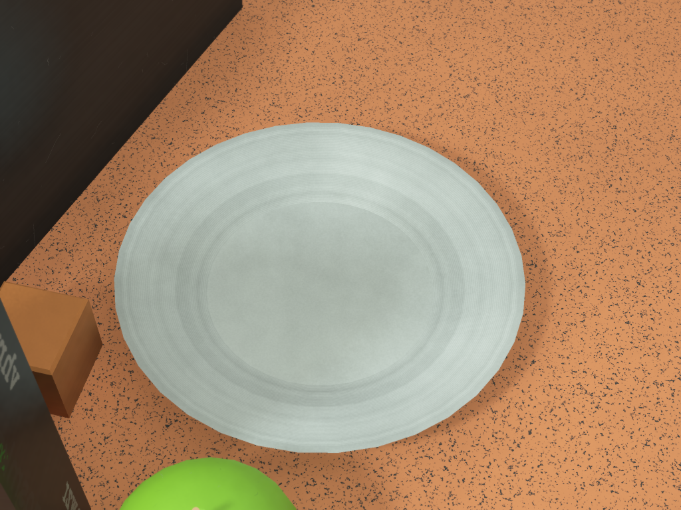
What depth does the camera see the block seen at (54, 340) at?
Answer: Approximately 40.4 cm.
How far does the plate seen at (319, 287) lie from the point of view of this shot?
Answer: The plate seen at (319, 287) sits about 46.5 cm away.
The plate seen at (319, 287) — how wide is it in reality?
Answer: The plate seen at (319, 287): about 18.2 cm.
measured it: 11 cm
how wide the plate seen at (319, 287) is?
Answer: 11 cm wide.
